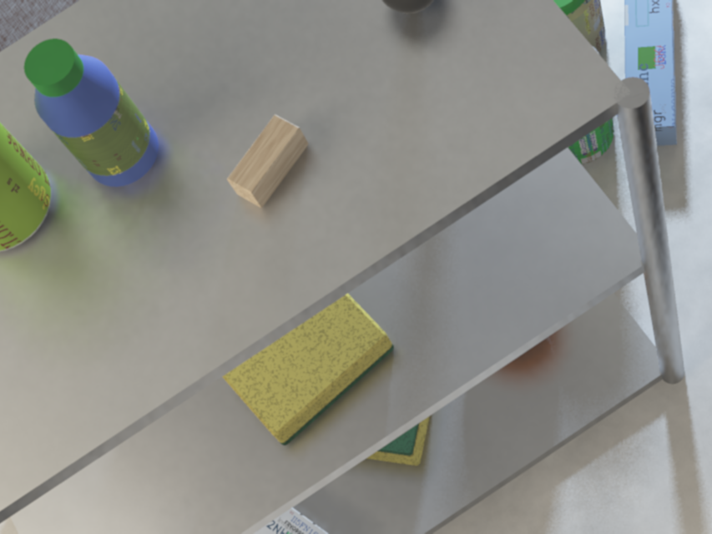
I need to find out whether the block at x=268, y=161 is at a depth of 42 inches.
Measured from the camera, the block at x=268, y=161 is 35 inches away.
